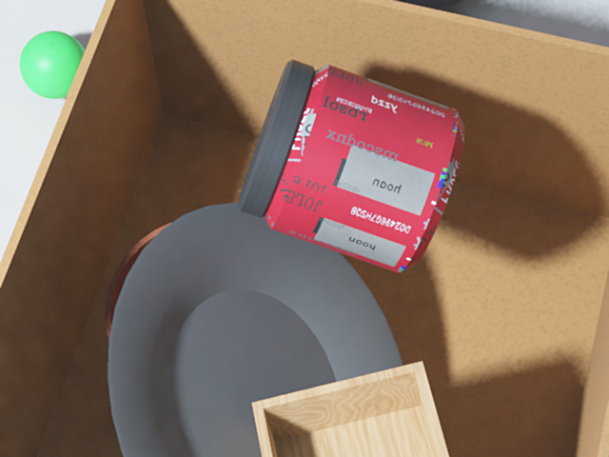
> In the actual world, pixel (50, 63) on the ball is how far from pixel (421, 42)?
25 cm.
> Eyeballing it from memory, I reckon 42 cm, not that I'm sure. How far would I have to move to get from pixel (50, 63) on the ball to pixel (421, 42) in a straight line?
25 cm.
